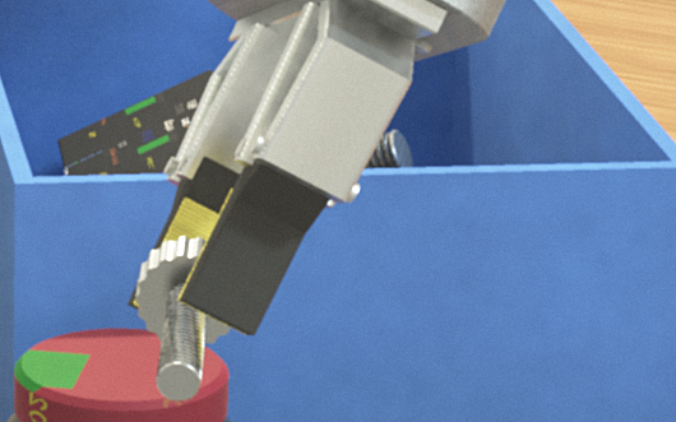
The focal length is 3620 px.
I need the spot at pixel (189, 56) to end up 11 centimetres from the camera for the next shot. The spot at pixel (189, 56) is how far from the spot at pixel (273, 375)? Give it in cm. 29.5 cm
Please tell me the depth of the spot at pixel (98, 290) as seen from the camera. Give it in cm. 104.2 cm
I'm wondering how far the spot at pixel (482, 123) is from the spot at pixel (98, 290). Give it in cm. 30.1 cm
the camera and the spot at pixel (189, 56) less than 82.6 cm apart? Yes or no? No
